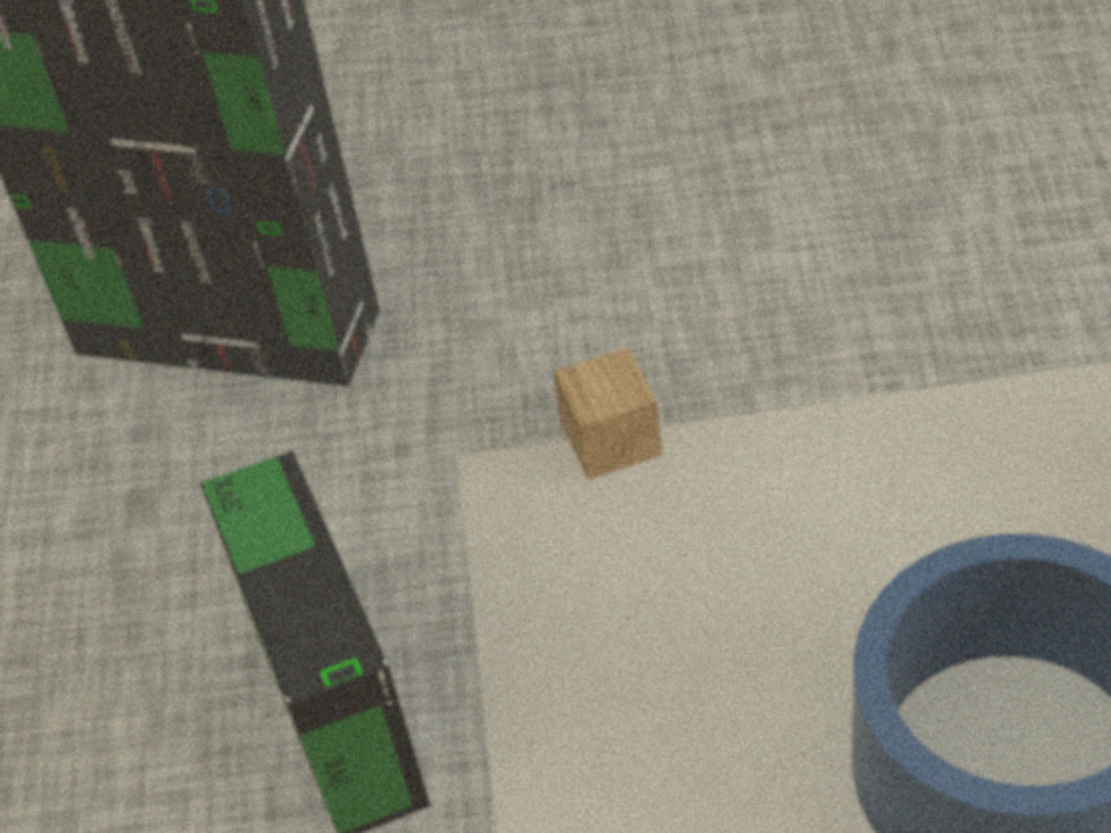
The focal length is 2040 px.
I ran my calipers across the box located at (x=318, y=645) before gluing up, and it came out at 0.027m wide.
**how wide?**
0.027m.

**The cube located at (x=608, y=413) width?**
0.029m.

